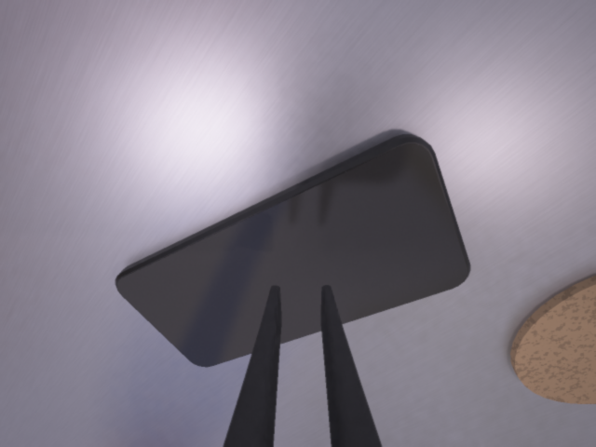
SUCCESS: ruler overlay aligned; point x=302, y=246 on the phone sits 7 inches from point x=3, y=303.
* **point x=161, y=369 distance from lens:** 7 inches
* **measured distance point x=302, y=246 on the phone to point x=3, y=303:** 7 inches
